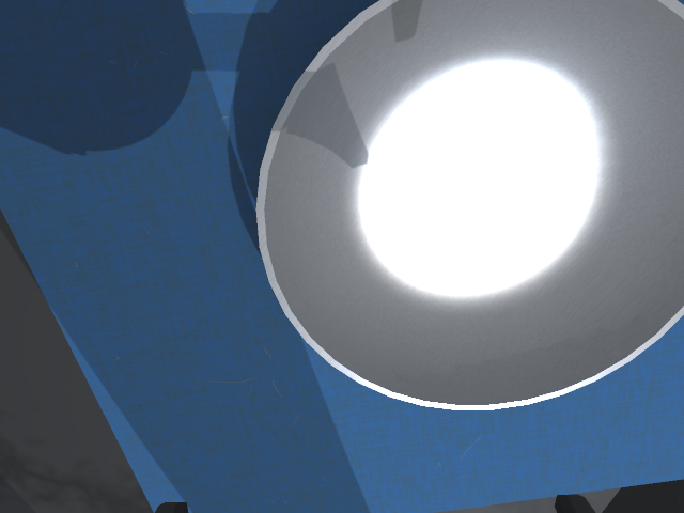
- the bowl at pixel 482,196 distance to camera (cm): 24
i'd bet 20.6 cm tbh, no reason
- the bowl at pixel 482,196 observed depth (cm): 24
